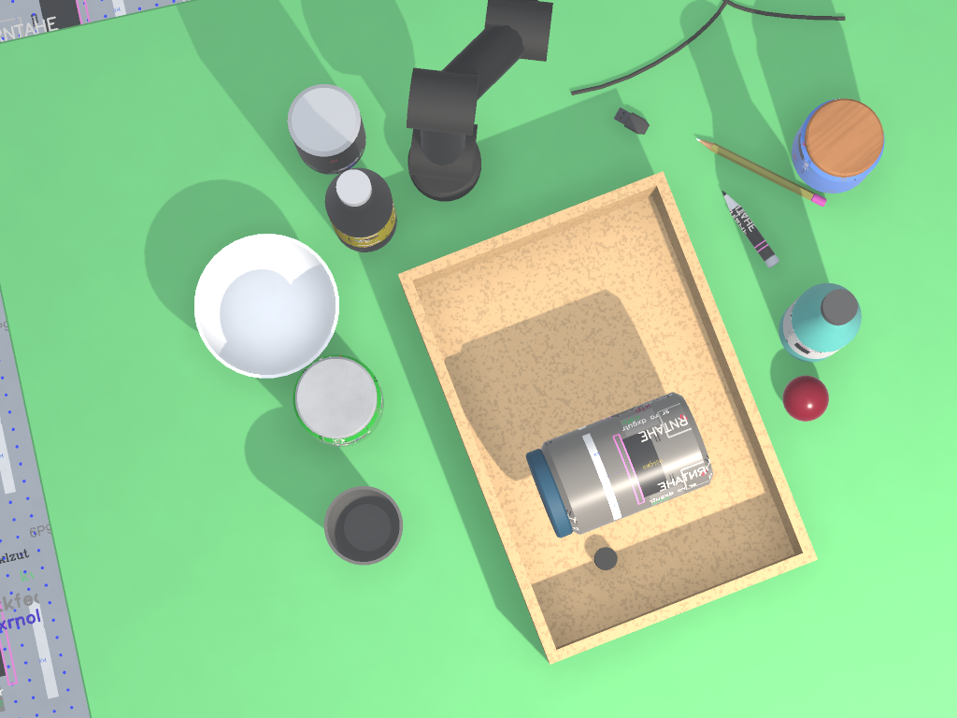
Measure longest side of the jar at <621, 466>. Estimated 0.5ft.
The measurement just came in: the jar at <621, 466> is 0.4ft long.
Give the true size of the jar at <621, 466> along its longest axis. 0.4ft end to end.
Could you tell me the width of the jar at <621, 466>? 0.2ft
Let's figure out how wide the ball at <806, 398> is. 0.1ft wide.
